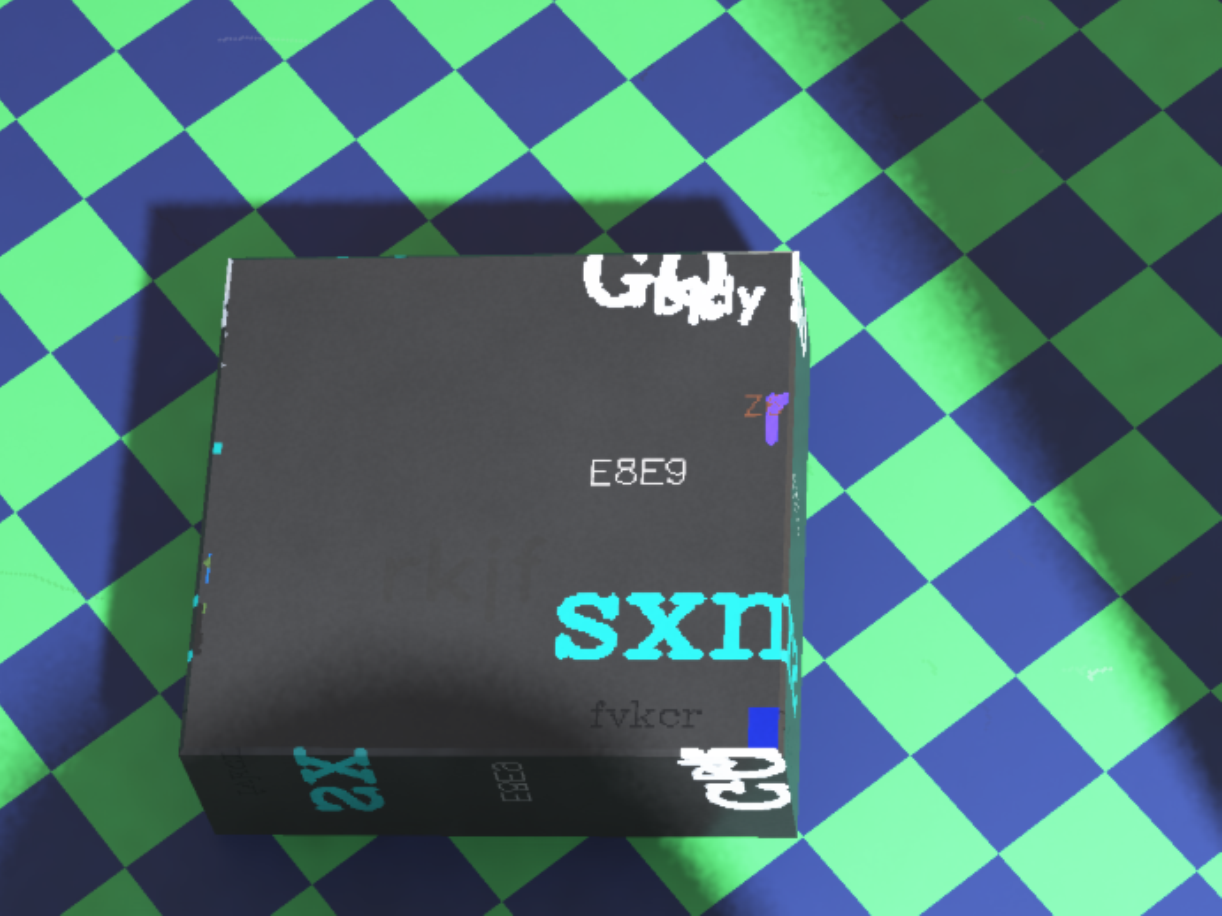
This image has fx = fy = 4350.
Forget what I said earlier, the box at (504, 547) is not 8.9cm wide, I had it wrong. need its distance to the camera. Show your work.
Real size: about 8.3 cm
Endpoints: (200, 541), (803, 545)
Size in the image = sqrt((803 - 200)^2 + (545 - 541)^2) = 603 px
Distance from the camera = focal length * real size / size in the image = 4350 * 8.3 / 603 = 59.9 cm
